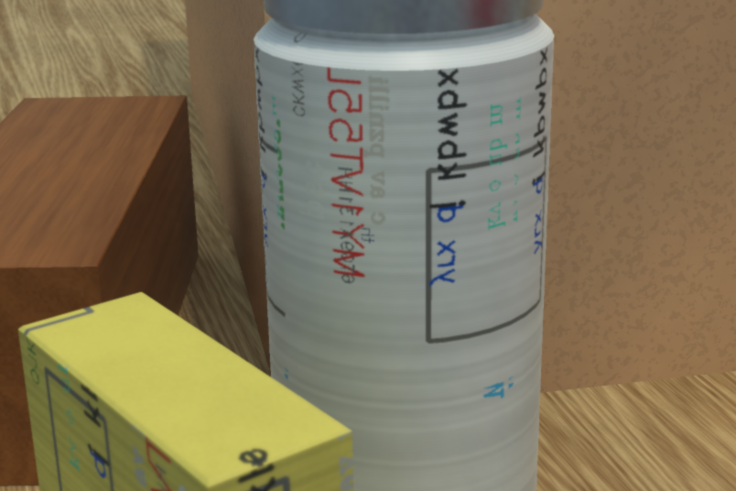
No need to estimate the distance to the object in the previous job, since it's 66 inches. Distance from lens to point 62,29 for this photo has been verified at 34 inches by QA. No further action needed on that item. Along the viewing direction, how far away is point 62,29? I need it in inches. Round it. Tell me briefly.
From what you told me, 34 inches.

